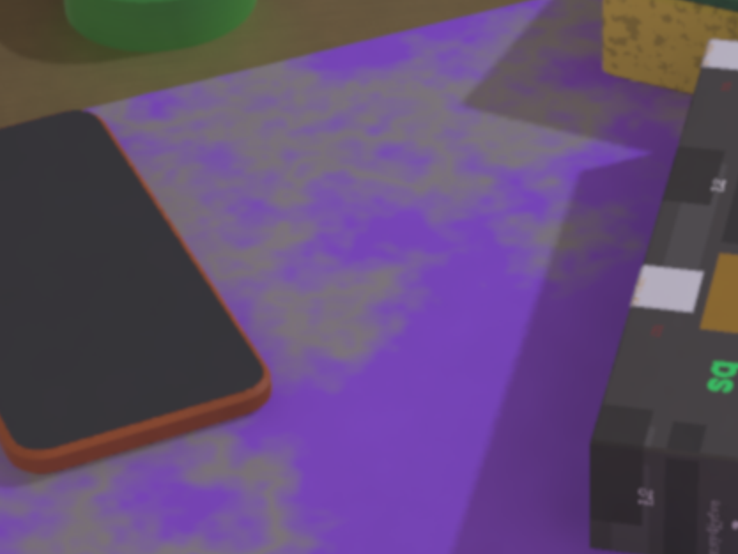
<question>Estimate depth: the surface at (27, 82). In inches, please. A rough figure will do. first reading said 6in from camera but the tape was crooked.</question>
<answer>40in</answer>
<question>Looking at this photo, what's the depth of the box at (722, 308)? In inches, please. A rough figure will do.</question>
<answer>33in</answer>
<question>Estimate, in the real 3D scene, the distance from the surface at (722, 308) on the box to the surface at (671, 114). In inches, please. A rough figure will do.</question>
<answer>6in</answer>
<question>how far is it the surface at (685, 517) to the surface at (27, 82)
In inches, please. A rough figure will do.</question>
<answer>12in</answer>
